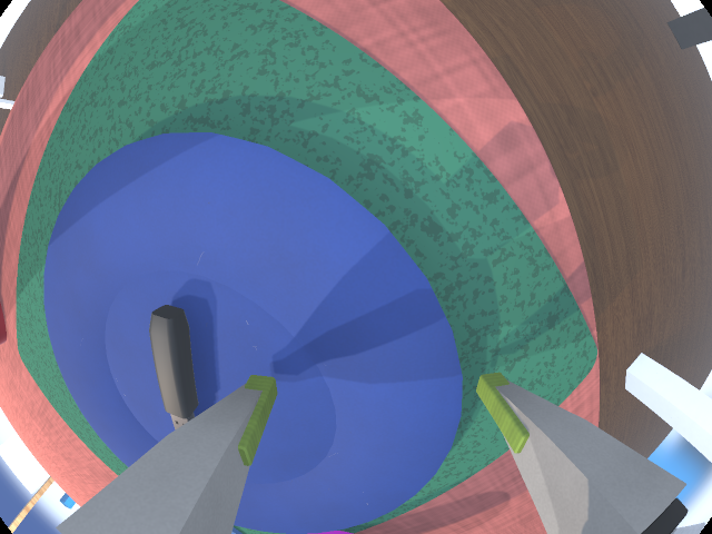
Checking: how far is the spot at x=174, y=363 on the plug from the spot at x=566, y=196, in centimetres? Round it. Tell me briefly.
About 108 centimetres apart.

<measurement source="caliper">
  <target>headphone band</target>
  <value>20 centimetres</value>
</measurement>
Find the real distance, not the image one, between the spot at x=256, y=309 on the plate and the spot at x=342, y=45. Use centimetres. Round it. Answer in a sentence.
That's roughly 9 centimetres.

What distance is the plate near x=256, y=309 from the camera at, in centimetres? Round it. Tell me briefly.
Somewhere near 8 centimetres.

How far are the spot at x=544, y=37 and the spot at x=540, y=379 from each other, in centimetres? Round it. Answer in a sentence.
The distance is about 126 centimetres.

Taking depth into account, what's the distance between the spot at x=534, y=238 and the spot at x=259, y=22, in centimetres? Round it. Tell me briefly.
roughly 12 centimetres

